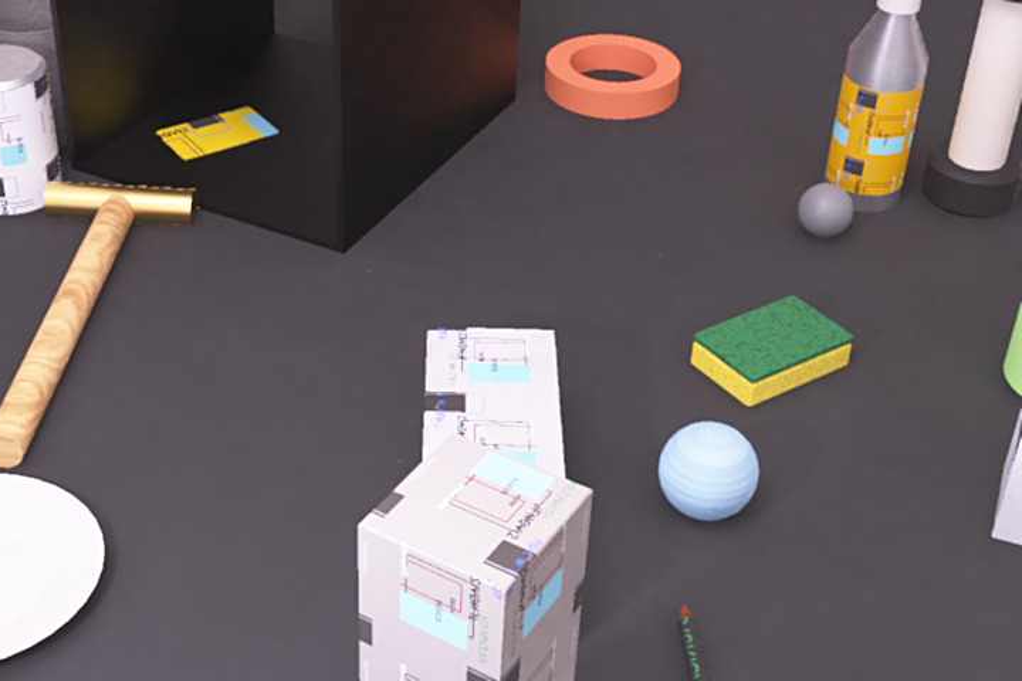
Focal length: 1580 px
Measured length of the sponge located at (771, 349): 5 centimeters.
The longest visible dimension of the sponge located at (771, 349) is 5 centimeters.
